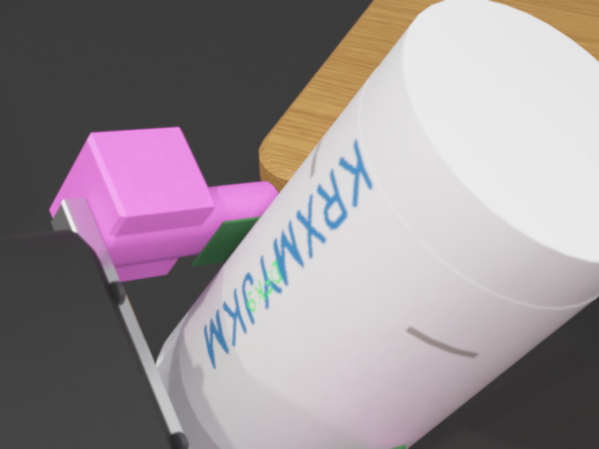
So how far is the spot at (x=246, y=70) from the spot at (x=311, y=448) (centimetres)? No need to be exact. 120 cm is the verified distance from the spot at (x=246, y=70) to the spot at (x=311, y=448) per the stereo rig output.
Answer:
I get 120 cm.
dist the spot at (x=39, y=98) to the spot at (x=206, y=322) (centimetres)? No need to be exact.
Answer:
I get 117 cm.
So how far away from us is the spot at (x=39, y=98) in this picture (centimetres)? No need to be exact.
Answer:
Depth: 131 cm.
